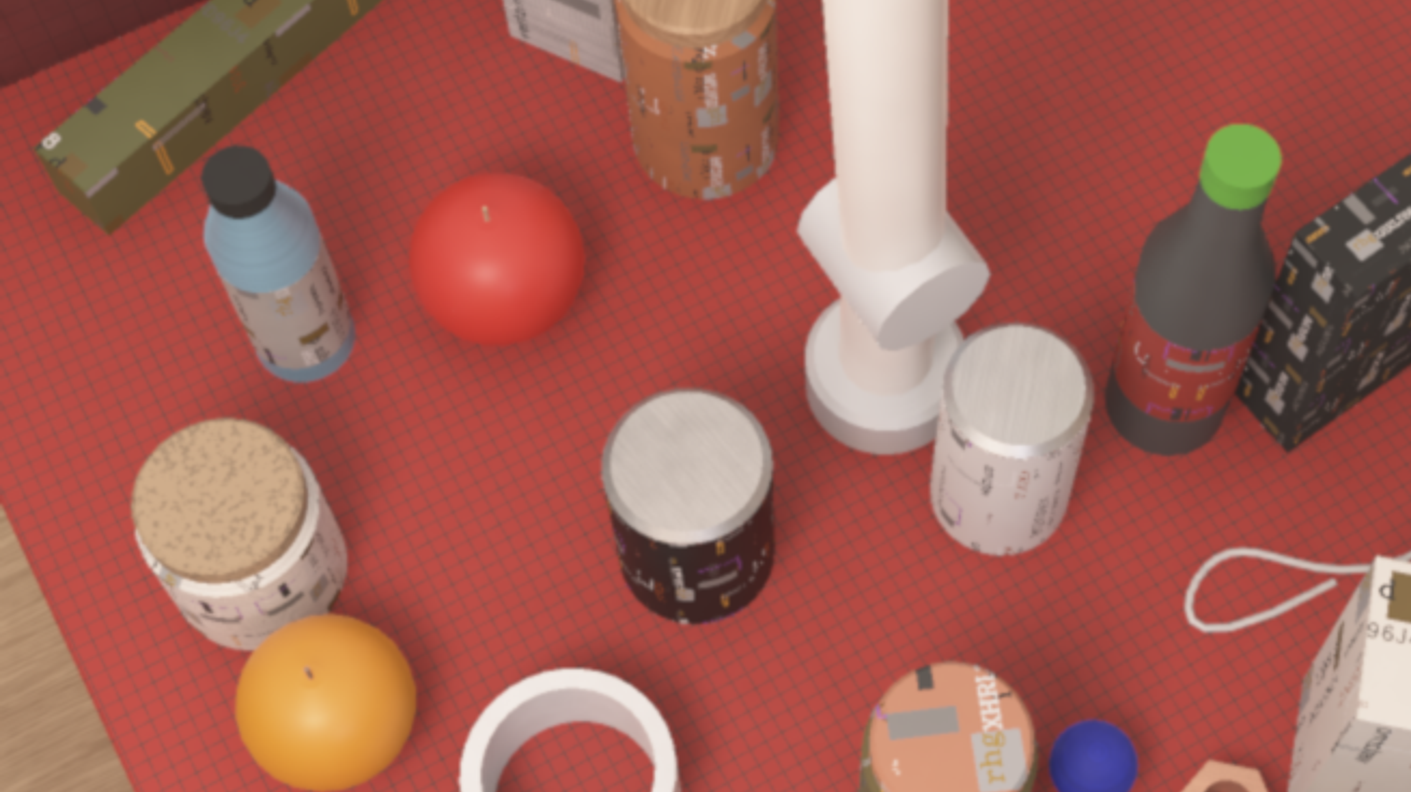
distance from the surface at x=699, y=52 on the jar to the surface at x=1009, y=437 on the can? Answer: ~23.4 cm
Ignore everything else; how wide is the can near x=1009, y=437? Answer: ~6.2 cm
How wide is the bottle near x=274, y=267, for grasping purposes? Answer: ~4.6 cm
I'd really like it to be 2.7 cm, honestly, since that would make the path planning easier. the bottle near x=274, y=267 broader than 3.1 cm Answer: yep
